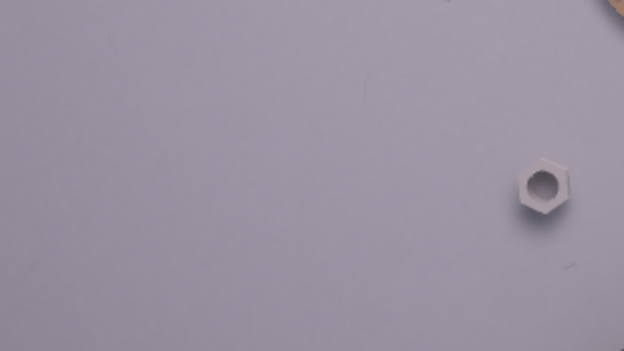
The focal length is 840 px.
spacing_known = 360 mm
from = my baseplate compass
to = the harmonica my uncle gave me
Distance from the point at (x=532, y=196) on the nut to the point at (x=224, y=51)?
129 mm
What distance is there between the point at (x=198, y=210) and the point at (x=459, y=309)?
109 mm
